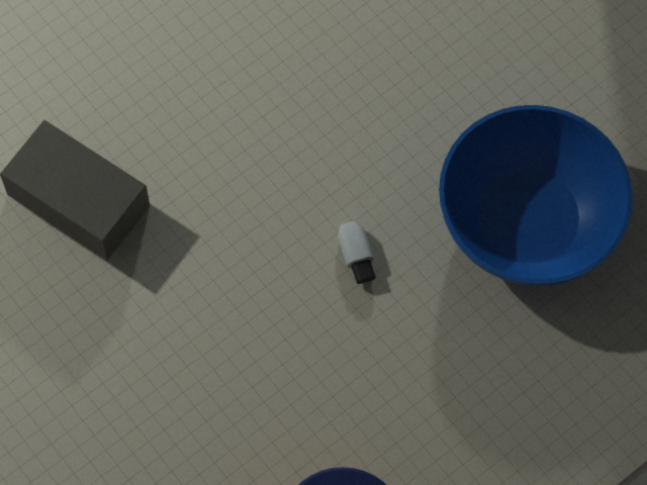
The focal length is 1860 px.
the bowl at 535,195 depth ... 117.7 centimetres.
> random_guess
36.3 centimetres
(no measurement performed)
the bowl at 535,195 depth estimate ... 117.7 centimetres.
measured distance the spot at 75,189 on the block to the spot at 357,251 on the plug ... 17.7 centimetres.
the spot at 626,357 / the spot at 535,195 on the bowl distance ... 11.8 centimetres.
